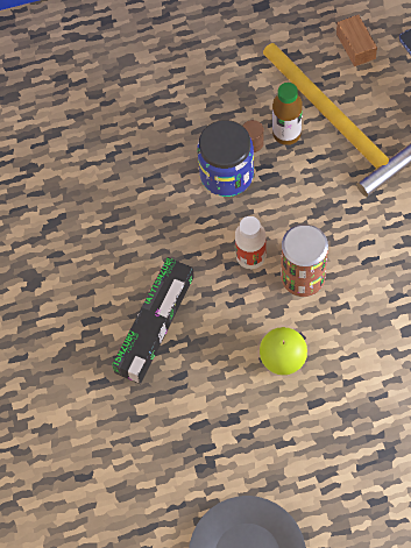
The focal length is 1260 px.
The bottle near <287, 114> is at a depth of 1.9 meters.
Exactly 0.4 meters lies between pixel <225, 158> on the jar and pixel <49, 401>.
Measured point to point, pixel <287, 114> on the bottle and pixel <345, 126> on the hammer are 0.1 meters apart.
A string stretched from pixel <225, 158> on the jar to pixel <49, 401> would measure 0.4 meters.
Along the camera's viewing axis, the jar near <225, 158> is 1.7 meters out.
